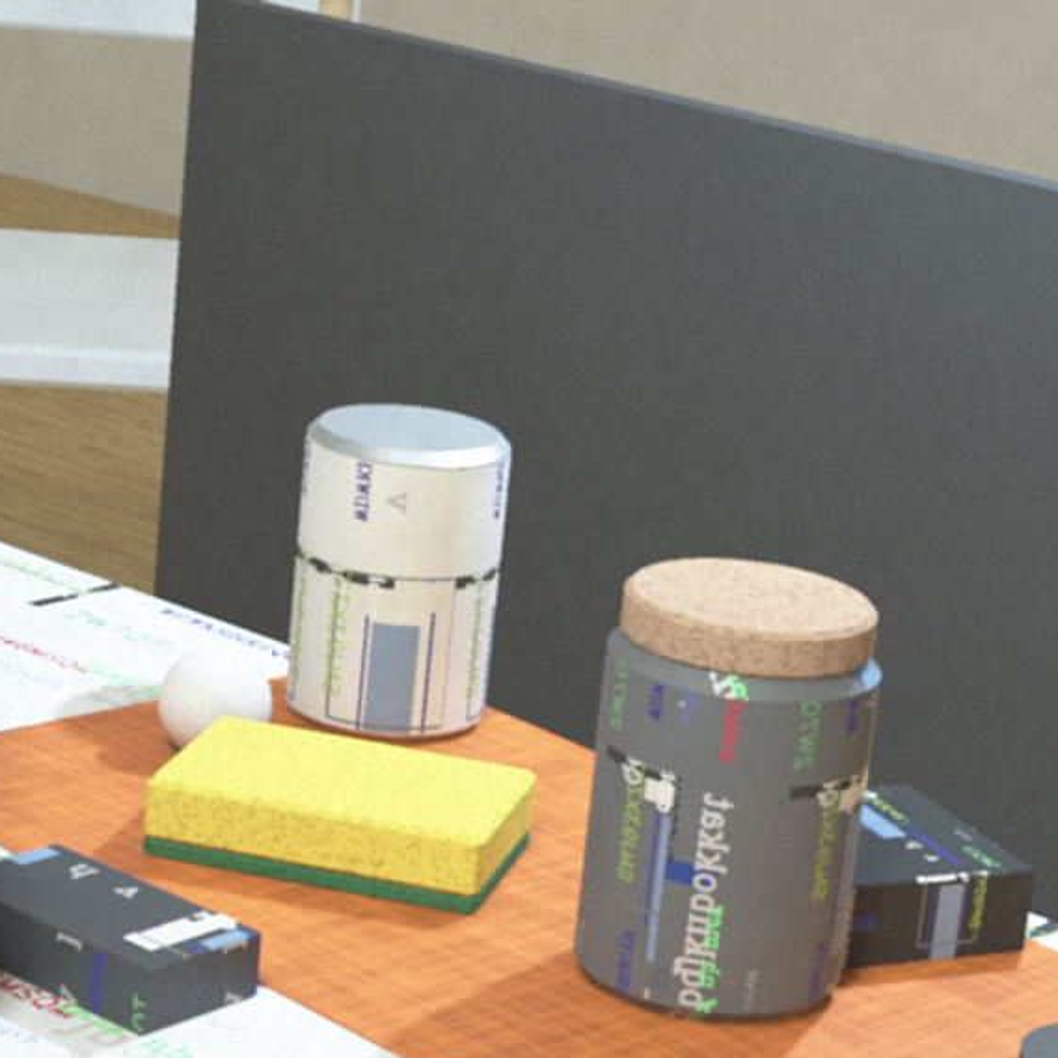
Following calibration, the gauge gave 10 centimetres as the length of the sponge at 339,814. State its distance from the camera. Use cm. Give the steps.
Physical span = 10.0 cm (as stated)
Opposite edges: (150, 780), (524, 847)
Span in the image = √((524 − 150)² + (847 − 780)²) = 380 px
Focal length ≈ 3540 px
Distance = focal length × physical span / span in the image = 3540 × 10.0 / 380 = 93.2 cm
